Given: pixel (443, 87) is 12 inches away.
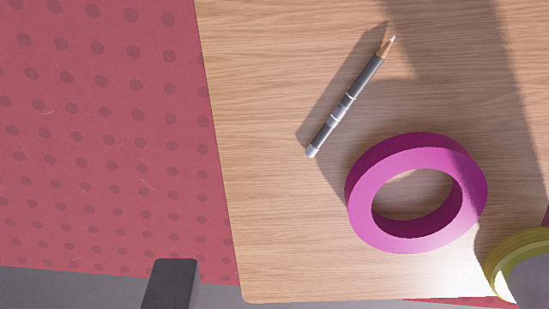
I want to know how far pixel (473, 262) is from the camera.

15.9 inches.

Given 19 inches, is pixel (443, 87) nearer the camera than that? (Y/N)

Y.

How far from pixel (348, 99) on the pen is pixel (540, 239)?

9 inches.

